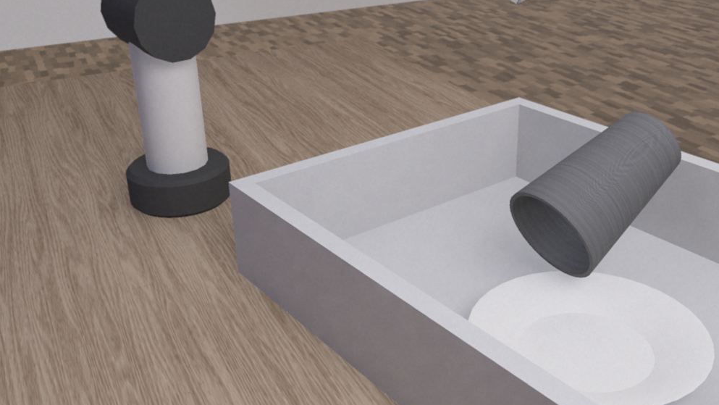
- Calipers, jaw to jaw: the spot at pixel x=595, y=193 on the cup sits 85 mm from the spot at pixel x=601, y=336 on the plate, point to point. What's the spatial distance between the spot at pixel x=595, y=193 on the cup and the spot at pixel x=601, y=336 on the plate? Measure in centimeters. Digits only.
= 8.5
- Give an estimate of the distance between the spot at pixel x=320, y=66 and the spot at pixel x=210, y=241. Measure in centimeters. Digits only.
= 46.8
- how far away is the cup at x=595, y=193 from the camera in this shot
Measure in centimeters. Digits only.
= 48.1
